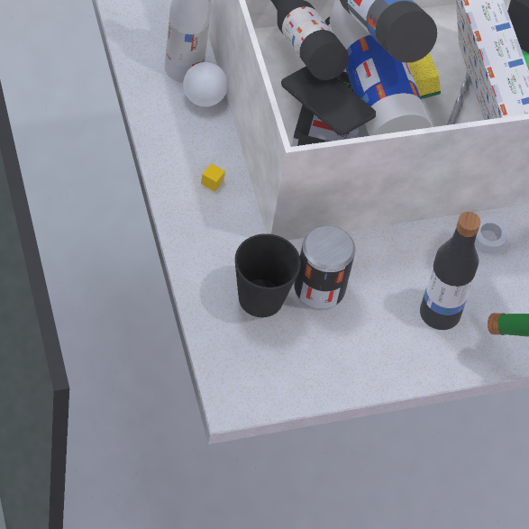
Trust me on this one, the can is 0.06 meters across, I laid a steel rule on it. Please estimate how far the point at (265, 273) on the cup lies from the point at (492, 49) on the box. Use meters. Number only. 0.4
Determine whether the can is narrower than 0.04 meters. no
